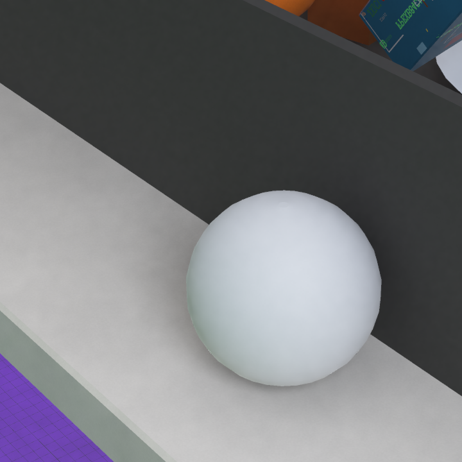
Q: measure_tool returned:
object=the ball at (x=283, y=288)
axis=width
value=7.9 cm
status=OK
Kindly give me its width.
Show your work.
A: Actual size = 7.9 cm (from the question)
So the width is 7.9 cm.
